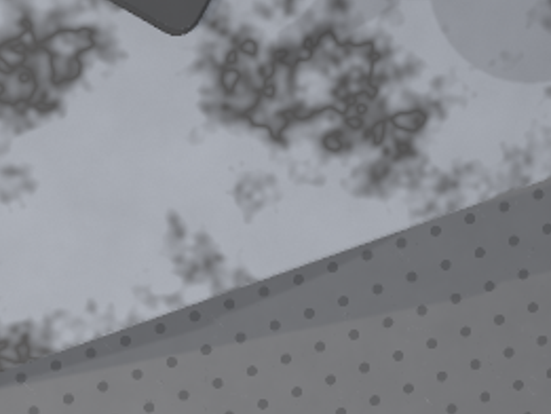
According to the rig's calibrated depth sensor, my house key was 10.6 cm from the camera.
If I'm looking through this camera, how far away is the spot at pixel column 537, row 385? Looks like 134.9 cm.
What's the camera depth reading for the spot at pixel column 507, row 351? 133 cm, roughly.
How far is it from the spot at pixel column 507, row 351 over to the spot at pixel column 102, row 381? I'd say 64.3 cm.
